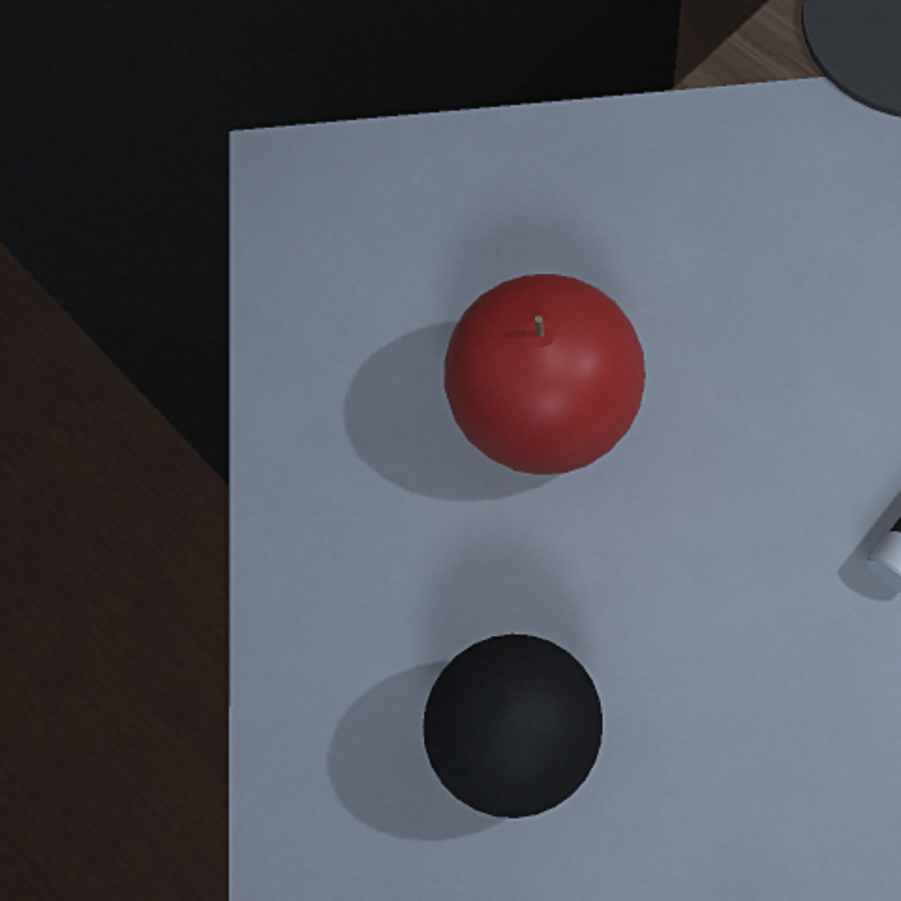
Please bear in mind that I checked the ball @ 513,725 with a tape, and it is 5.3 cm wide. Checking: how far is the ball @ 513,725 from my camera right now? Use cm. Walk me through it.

Actual span ≈ 5.3 cm (from the question)
Edges: (423, 726), (601, 726)
Span in pixels = 601 − 423 = 178 px
Focal length ≈ 1170 px
Depth = focal length × actual span / span in pixels = 1170 × 5.3 / 178 = 34.8 cm
